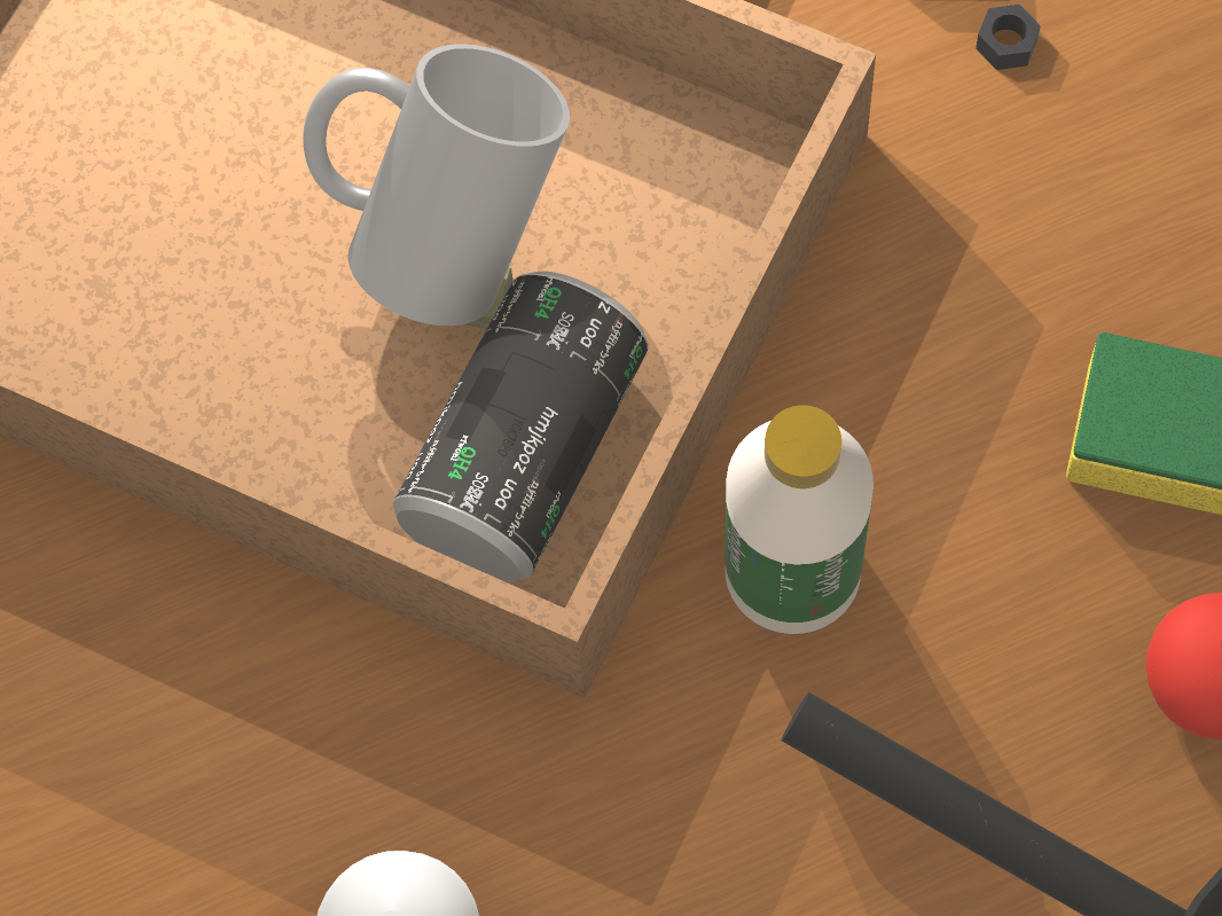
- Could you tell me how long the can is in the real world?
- Probably 13 centimetres.
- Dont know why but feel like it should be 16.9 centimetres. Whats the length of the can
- Estimated 13 centimetres.
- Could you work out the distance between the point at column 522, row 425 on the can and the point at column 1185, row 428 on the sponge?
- Approximately 28.6 centimetres.
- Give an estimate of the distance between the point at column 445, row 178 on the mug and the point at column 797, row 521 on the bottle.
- It's about 21 centimetres.
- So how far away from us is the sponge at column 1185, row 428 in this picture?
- Around 125.6 centimetres.
